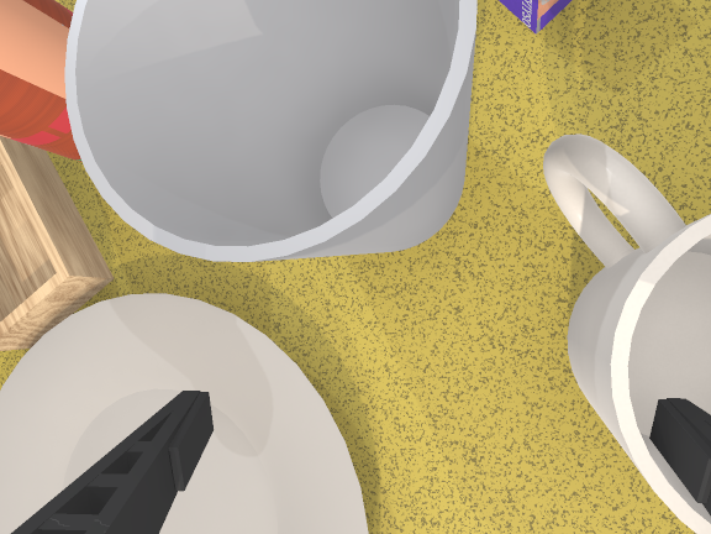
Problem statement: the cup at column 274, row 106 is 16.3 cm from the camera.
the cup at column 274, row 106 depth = 16.3 cm
